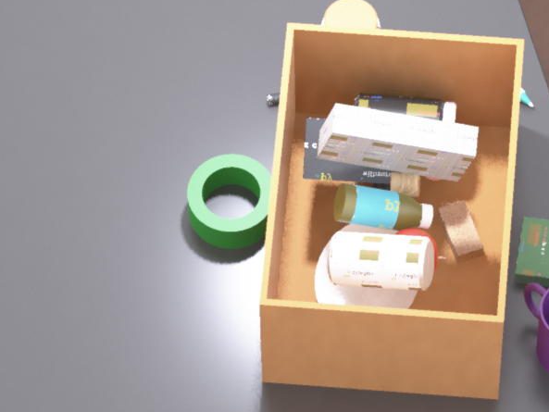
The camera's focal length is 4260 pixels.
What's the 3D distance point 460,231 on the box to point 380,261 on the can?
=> 26 cm
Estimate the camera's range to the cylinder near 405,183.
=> 536 cm
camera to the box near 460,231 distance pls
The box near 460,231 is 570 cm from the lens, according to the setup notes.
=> 570 cm
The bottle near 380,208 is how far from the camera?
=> 553 cm
